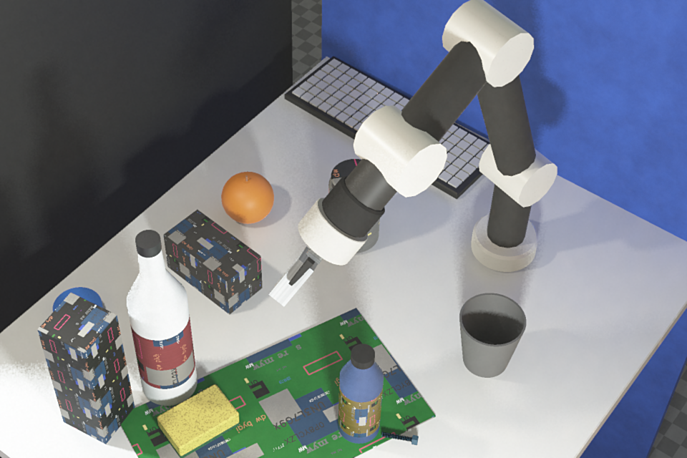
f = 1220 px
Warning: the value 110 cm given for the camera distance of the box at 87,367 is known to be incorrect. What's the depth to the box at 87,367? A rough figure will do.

Close to 147 cm.

